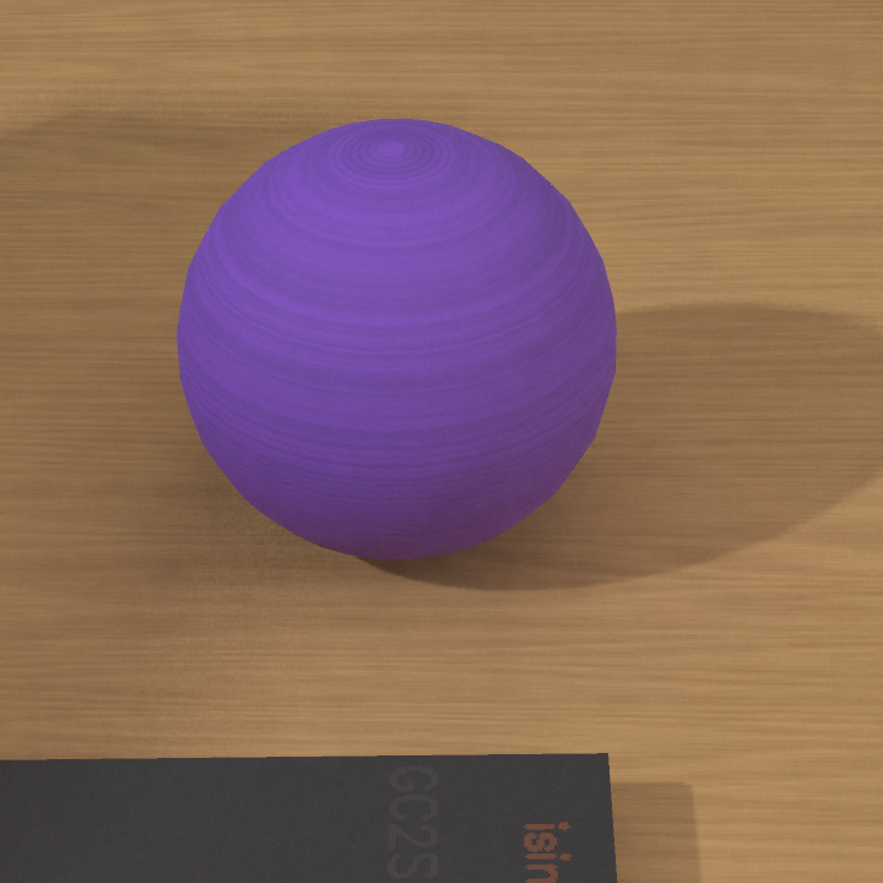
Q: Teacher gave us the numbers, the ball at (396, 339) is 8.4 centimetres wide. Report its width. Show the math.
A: Physical size ≈ 8.4 cm (your figure)
So the width is 8.4 cm.
